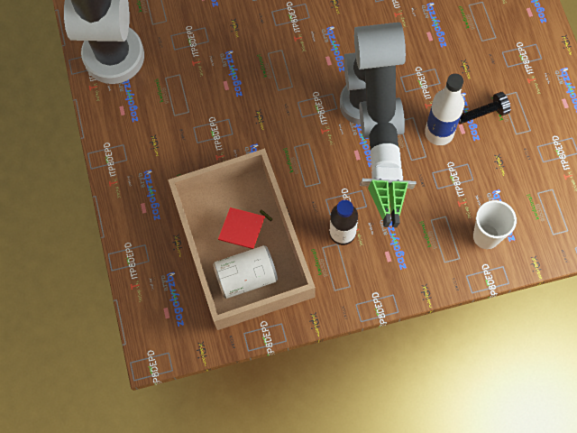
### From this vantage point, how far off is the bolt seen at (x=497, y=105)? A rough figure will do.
The camera is 194 centimetres from the bolt seen at (x=497, y=105).

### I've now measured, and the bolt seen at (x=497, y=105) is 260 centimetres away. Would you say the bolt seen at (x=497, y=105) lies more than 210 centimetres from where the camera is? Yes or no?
Yes

